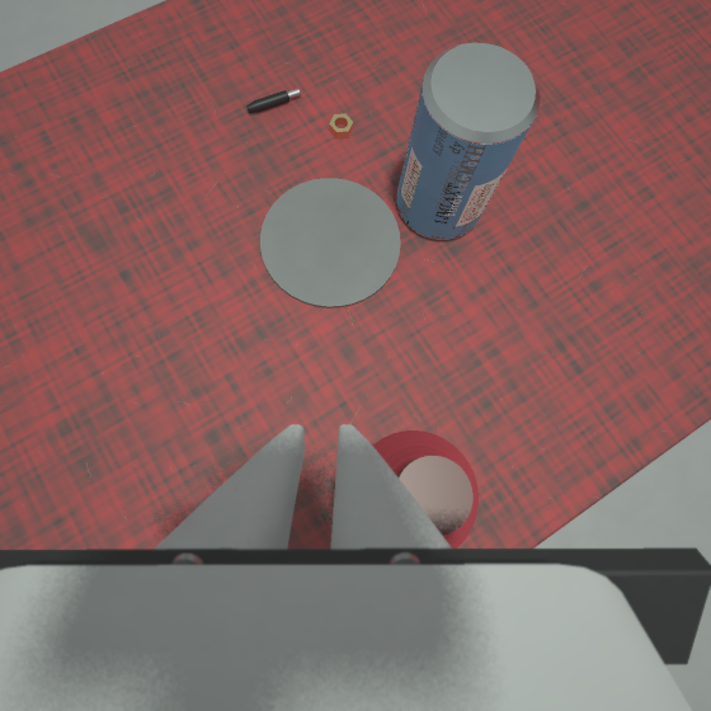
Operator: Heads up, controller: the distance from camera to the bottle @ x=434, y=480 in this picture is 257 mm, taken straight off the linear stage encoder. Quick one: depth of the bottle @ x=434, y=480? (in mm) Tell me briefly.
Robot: Using the given value, 257 mm.
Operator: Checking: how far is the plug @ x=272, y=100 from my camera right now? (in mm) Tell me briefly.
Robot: The camera is 519 mm from the plug @ x=272, y=100.
